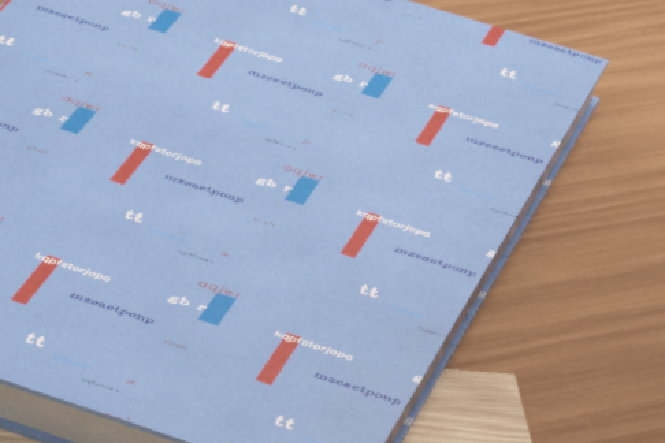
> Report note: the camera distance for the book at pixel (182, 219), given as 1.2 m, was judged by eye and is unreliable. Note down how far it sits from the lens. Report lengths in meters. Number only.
0.642
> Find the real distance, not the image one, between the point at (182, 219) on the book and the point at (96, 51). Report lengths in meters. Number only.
0.067
